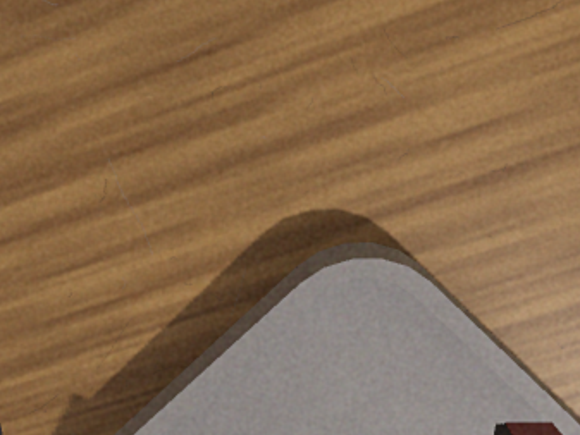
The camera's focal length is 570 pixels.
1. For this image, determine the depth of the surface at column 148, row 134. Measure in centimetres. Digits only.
14.4
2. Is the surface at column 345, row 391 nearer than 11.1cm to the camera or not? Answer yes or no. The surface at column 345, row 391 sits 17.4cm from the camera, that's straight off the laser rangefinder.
no
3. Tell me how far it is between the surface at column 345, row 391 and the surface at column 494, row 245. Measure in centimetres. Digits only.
6.1
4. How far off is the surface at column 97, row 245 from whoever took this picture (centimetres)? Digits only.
15.6
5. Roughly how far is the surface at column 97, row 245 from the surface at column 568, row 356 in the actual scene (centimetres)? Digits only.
14.3
